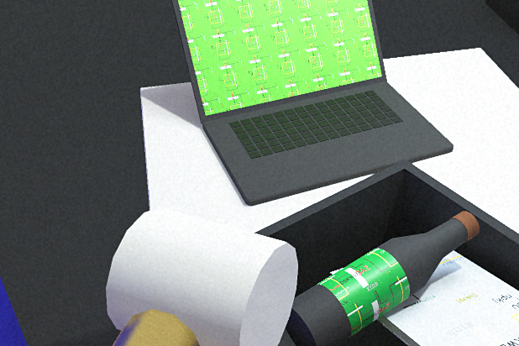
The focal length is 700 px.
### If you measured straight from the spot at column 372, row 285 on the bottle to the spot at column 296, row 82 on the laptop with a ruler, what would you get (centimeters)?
60.6cm

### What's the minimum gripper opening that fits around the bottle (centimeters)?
5.7cm

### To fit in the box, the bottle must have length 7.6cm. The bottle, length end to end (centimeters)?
23.5cm

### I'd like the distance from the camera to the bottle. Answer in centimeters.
67.2cm

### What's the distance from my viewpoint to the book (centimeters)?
68.7cm

